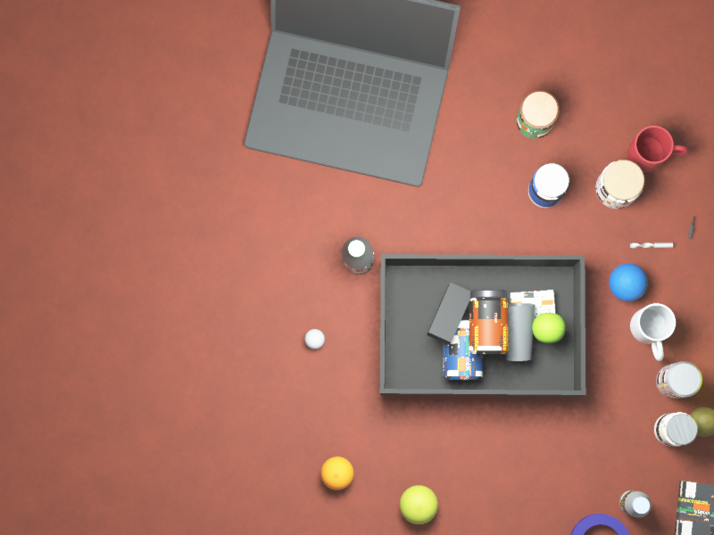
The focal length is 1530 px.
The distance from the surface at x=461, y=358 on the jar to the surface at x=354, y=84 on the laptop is 0.58m.
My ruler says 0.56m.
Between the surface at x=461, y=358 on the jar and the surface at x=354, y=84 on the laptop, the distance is 0.56m.
